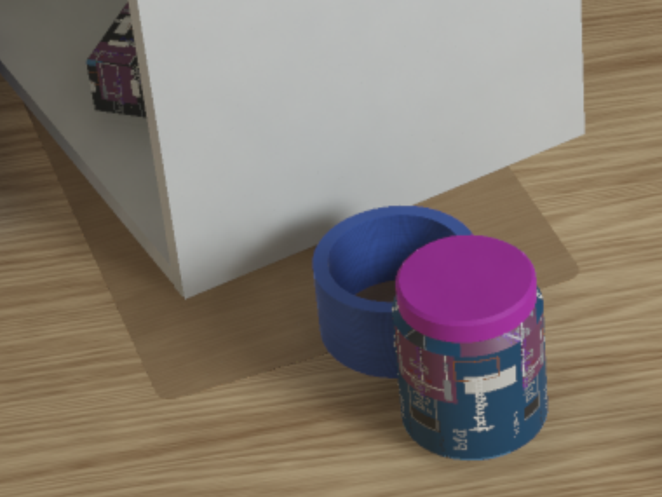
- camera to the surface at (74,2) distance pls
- 1.72 m
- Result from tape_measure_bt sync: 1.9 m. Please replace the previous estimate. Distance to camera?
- 1.9 m
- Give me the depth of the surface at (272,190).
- 1.64 m
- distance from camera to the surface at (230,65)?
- 1.57 m
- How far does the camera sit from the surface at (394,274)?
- 1.65 m
